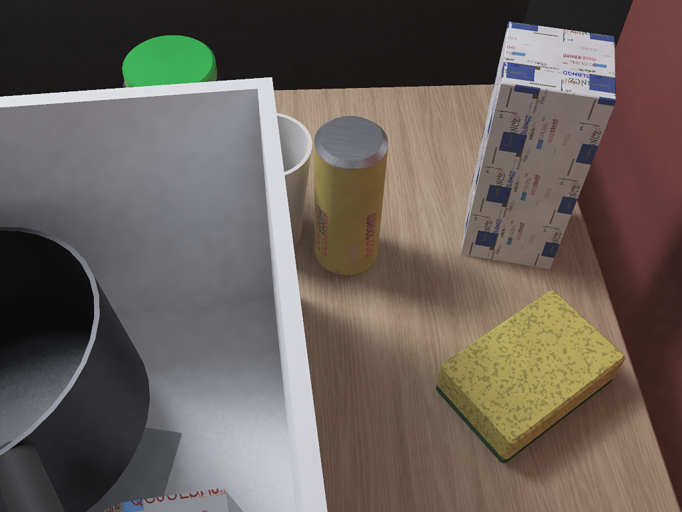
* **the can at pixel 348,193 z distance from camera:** 562 millimetres.
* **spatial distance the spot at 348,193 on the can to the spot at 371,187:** 17 millimetres.
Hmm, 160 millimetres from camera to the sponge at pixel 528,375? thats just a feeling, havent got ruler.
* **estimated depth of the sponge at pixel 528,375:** 553 millimetres.
